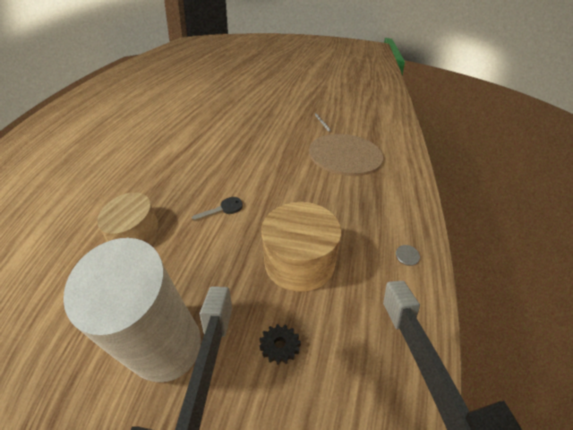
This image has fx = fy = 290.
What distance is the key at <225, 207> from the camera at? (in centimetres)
27.6 centimetres

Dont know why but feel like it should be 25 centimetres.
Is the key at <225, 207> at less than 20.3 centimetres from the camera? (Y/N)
N

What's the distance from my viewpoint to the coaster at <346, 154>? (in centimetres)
34.4 centimetres

